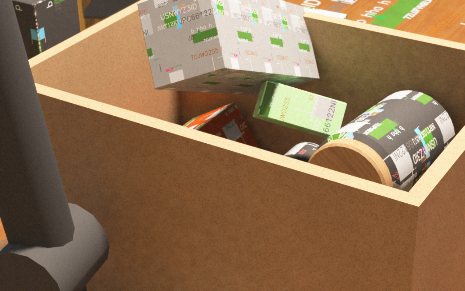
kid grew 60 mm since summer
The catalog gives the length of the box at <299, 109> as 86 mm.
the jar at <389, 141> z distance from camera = 859 mm
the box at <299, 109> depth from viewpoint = 922 mm
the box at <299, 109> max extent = 86 mm
